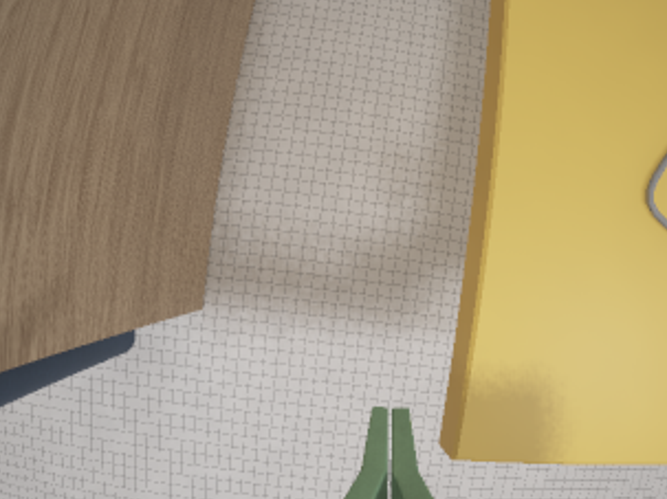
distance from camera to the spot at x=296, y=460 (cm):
106.6
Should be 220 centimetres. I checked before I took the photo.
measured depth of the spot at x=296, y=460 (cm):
220
